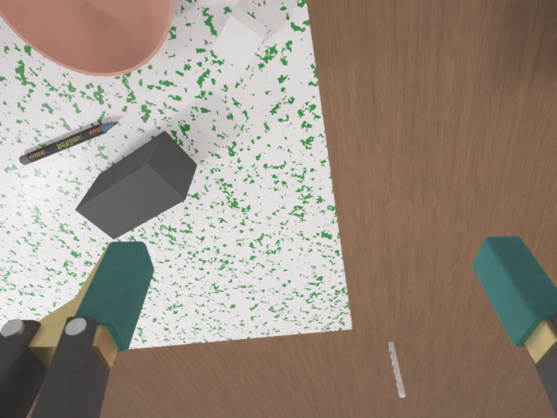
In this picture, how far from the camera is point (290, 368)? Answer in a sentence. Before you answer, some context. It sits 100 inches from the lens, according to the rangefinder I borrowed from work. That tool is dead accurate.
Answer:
You said it's 100 inches.
